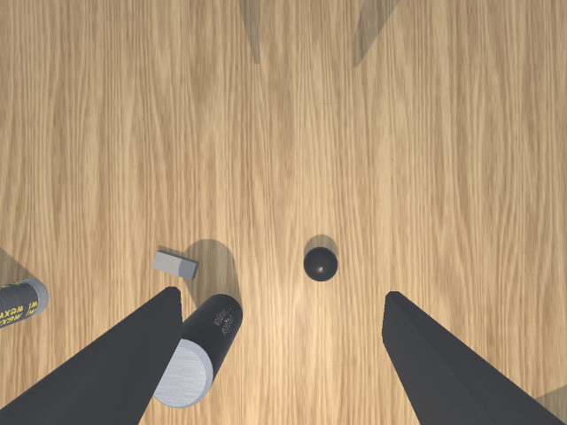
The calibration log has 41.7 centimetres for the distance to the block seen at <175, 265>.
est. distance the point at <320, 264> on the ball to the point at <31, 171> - 47.4 centimetres.
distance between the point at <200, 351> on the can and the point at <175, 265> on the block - 18.1 centimetres.
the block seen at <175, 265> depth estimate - 41.7 centimetres.
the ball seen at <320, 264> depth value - 37.5 centimetres.
